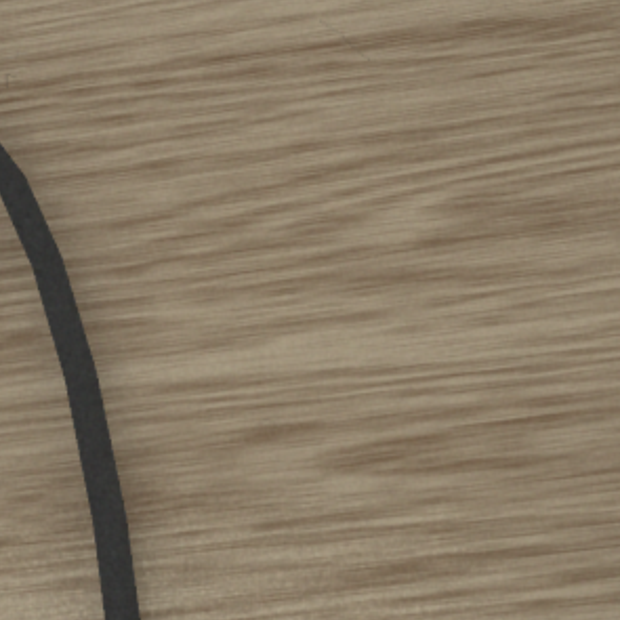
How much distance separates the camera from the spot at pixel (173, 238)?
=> Roughly 13.6 centimetres from the viewpoint.
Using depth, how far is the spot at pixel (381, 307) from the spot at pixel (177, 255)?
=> They're about 3.4 centimetres apart.
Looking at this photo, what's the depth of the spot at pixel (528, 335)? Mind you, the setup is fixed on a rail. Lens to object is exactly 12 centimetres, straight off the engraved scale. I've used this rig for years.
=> It's 12 centimetres.
